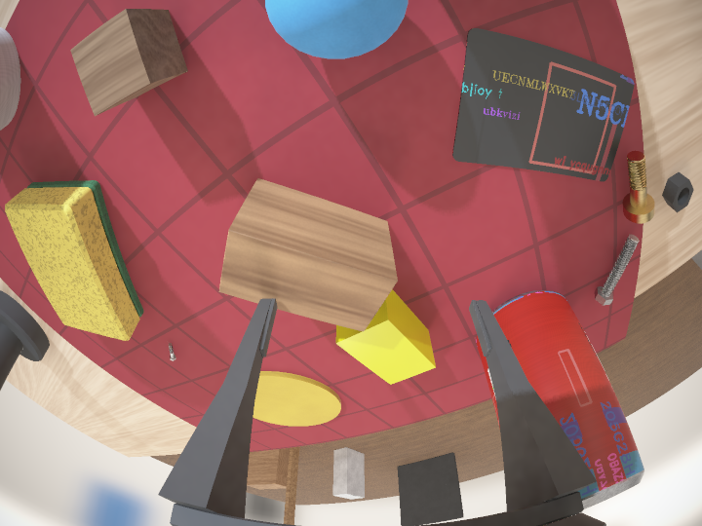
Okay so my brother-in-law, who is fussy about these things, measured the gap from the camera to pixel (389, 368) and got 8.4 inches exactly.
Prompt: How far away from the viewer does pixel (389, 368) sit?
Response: Measured from the camera, pixel (389, 368) is 8.4 inches away.

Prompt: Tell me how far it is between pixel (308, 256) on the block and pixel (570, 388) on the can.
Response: The distance from pixel (308, 256) on the block to pixel (570, 388) on the can is 6.5 inches.

